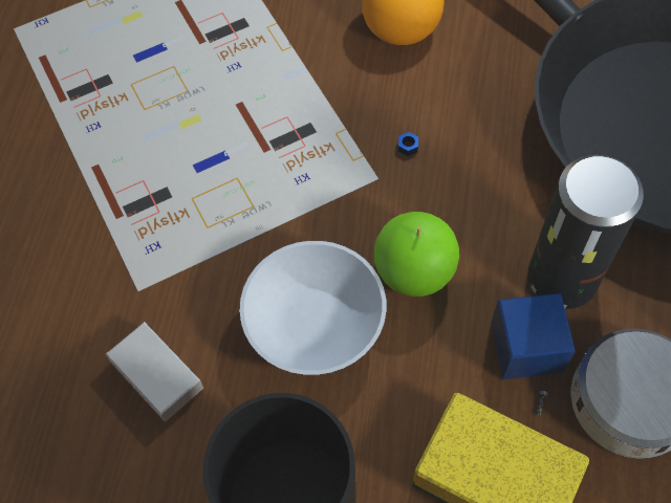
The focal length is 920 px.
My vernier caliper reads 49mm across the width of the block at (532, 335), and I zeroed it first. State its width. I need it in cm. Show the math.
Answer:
Actual size = 4.9 cm (given)
No estimate is needed, so the answer is 4.9 cm.
